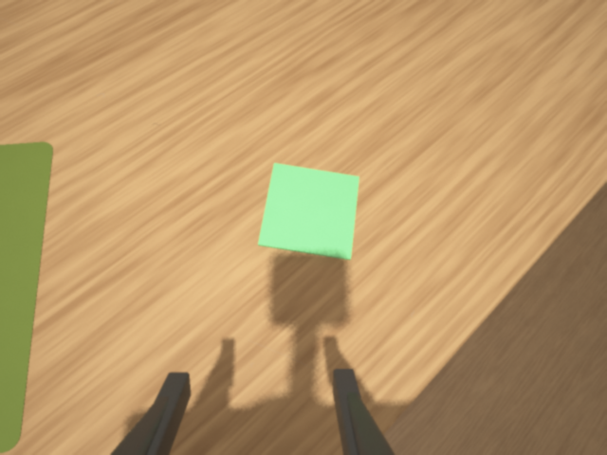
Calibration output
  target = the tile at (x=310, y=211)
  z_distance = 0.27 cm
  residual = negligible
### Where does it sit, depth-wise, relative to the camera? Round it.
Roughly 0.27 m. The 0.27 cm figure must have the wrong number or unit.

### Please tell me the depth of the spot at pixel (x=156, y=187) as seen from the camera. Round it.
roughly 0.27 m

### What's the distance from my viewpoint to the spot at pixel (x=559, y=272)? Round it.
roughly 1.14 m

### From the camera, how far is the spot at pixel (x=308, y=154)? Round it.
roughly 0.29 m

